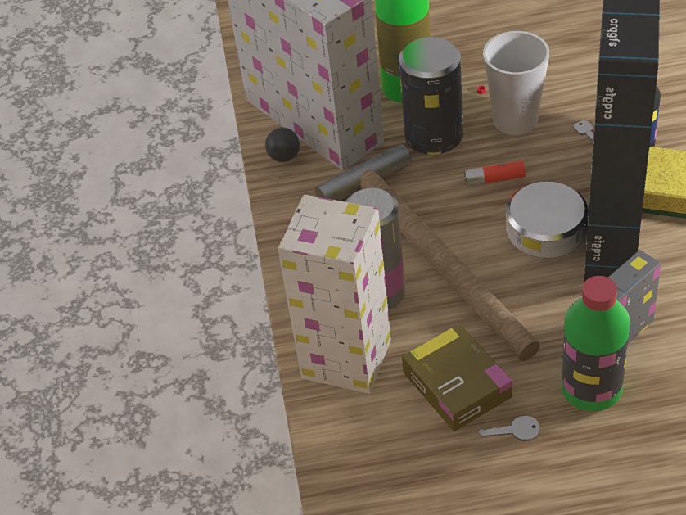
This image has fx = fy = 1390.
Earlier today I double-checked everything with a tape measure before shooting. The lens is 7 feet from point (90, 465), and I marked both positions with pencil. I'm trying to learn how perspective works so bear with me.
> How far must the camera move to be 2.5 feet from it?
4.5 feet
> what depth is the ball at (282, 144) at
about 5 feet
